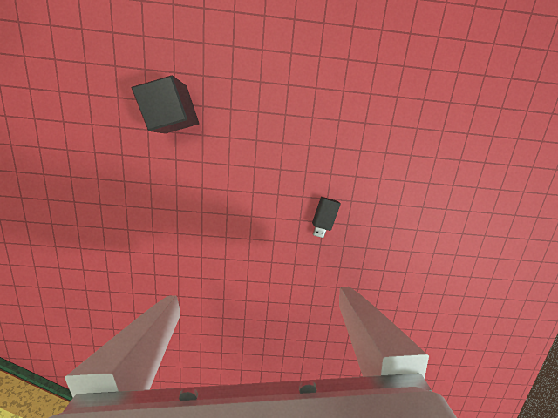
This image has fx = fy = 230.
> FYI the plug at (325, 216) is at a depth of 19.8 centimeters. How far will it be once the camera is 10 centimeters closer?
9.8 centimeters.
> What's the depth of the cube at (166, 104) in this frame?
About 15.6 centimeters.
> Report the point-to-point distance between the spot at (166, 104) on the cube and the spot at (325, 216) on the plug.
About 14.6 centimeters.
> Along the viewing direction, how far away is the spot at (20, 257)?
About 21.3 centimeters.
